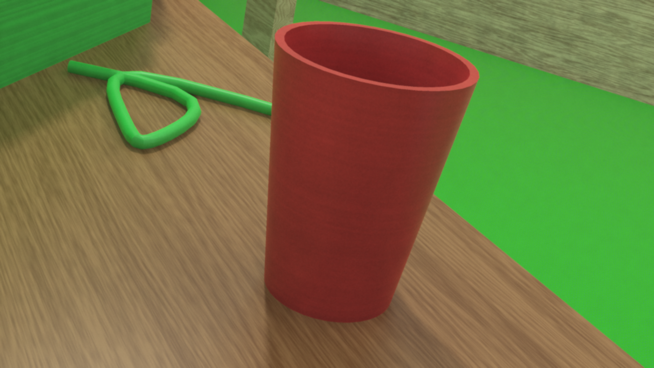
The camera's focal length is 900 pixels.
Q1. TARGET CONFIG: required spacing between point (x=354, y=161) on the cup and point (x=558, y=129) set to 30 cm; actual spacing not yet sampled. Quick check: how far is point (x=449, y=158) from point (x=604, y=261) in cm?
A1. 59.8 centimeters

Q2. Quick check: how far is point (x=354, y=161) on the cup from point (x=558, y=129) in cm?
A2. 288.2 centimeters

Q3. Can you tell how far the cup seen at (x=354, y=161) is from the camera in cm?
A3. 27 centimeters

